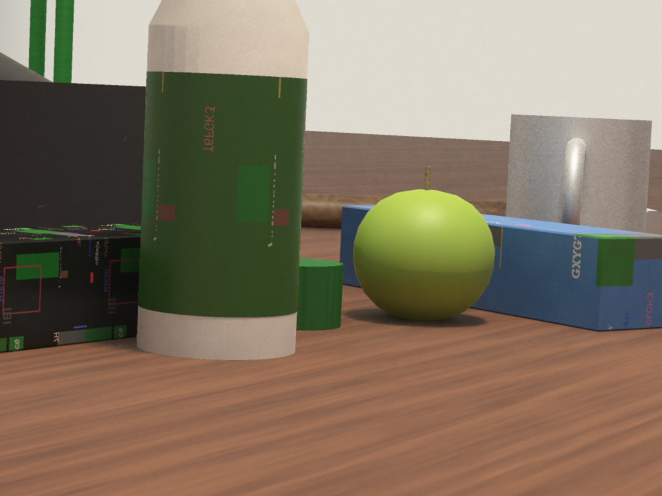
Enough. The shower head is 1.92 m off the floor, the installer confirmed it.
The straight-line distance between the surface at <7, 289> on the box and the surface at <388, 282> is 0.19 m.
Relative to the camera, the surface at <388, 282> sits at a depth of 0.73 m.
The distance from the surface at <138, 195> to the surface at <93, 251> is 0.13 m.
